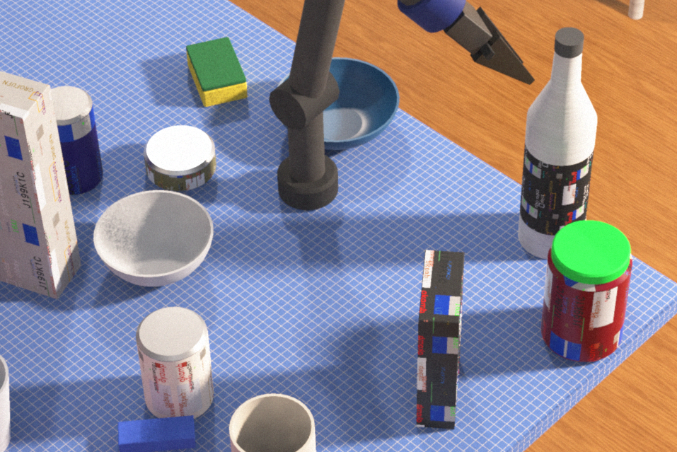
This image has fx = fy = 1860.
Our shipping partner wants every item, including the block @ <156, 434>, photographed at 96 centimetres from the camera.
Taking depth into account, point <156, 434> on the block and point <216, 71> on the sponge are 56 centimetres apart.
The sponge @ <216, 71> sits 232 centimetres from the camera.
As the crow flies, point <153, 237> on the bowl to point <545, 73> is 153 centimetres.
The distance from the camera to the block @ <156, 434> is 194 centimetres.
